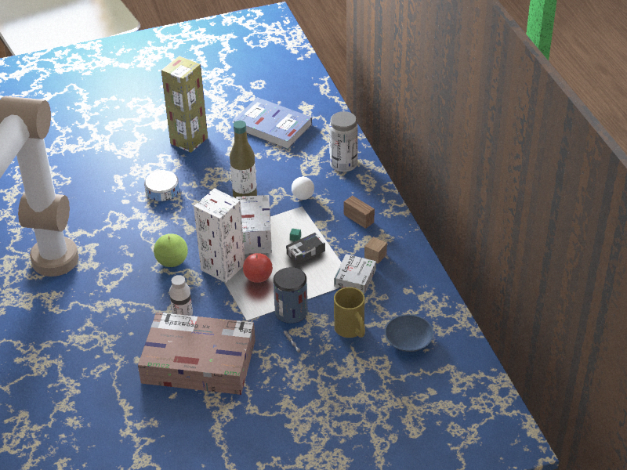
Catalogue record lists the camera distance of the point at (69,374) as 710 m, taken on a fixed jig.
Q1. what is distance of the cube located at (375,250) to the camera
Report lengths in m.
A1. Approximately 2.84 m

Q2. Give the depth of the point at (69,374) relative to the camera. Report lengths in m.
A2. Roughly 2.63 m. The 710 m figure must have the wrong number or unit.

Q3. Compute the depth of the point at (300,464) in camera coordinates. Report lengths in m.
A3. Approximately 2.45 m

